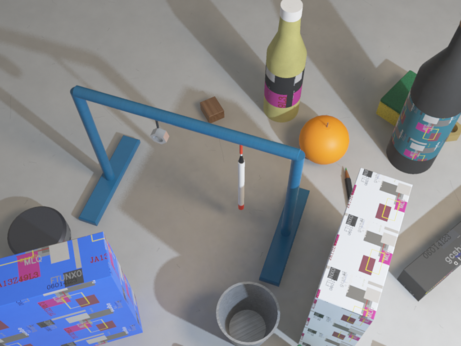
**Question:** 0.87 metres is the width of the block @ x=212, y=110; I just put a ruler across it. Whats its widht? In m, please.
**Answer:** That 0.87 metres doesn't fit this picture. I'd estimate 0.032 metres.

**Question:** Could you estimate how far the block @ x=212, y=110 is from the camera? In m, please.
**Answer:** ~0.939 metres

